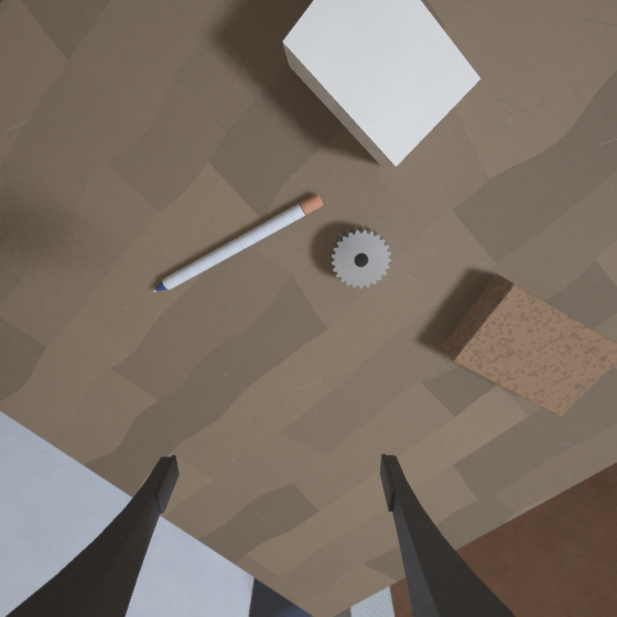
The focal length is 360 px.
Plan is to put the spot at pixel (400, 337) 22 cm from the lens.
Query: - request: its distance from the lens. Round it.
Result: 30 cm, roughly.
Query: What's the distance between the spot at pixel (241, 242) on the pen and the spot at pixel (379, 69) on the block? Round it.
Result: approx 14 cm
